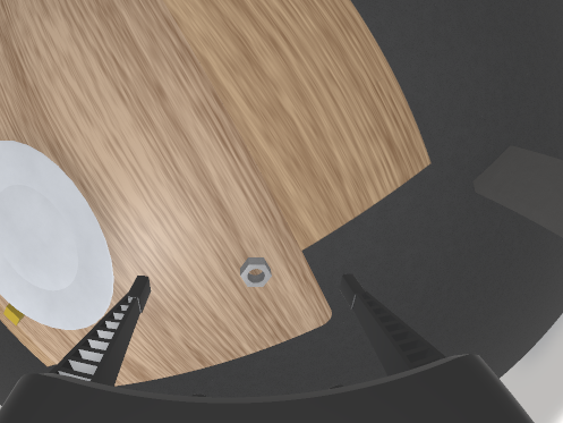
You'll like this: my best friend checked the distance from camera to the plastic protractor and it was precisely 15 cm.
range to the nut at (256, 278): 26 cm.
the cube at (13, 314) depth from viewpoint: 22 cm.
